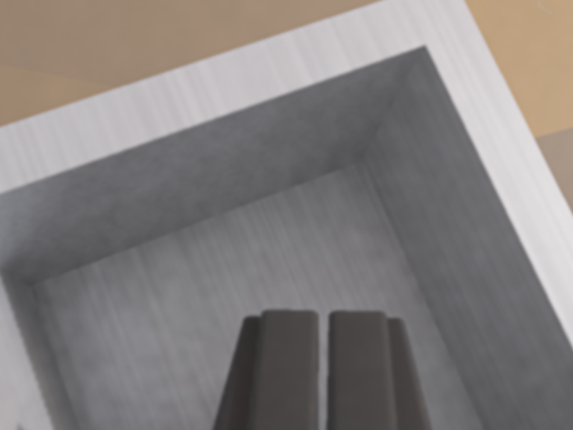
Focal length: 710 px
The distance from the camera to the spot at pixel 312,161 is 5 inches.
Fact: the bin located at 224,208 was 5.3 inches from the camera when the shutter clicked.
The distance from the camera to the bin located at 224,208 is 5.3 inches.
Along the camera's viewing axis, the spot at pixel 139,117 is 3.5 inches out.
